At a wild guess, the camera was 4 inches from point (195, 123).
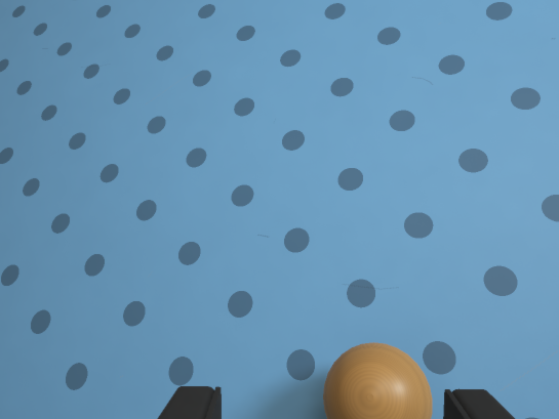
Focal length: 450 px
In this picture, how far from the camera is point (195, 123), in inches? About 12 inches.
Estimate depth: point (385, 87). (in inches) About 10 inches.
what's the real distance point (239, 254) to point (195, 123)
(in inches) About 4 inches.
